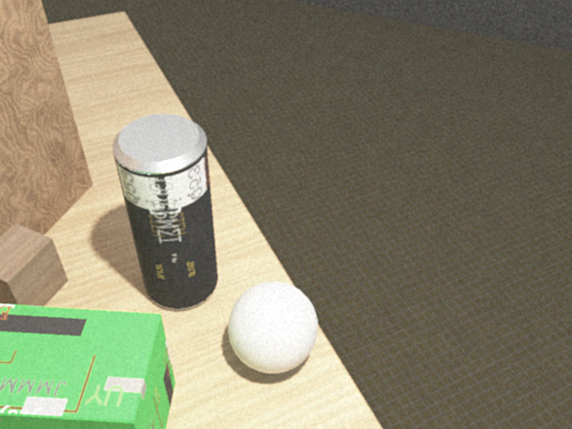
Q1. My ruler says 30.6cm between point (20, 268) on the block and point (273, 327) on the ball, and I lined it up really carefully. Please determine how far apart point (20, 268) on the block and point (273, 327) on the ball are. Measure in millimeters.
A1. A straight line from point (20, 268) on the block to point (273, 327) on the ball would be 306 mm long.

